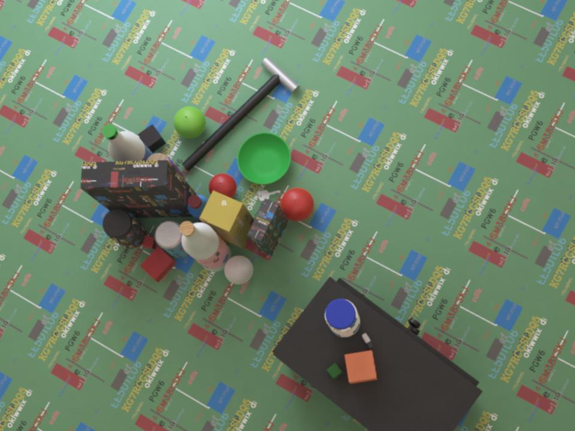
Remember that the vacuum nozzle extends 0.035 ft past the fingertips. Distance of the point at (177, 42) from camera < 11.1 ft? Yes
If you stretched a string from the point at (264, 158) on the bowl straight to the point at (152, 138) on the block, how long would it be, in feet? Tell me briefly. 0.9 ft or so.
